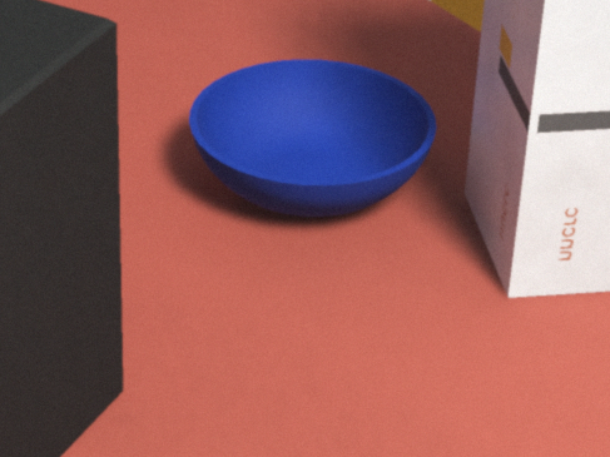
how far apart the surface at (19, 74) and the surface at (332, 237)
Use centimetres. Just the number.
22.6
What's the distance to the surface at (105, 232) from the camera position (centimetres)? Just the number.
63.9
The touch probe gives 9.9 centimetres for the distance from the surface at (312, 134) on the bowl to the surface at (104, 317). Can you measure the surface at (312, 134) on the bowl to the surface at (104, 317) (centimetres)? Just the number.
9.9
